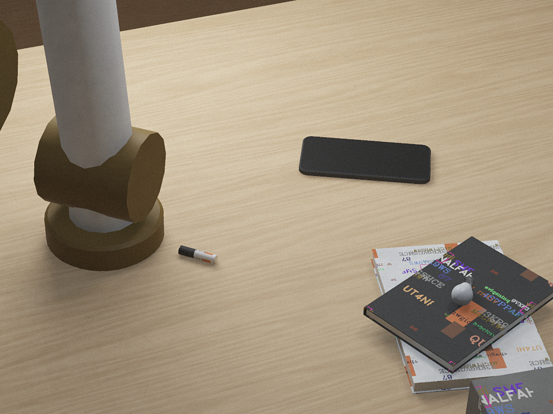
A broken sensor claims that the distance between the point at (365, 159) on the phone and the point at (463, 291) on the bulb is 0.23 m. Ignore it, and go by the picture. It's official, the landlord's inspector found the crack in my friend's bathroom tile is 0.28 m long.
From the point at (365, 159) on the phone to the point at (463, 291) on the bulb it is 0.31 m.
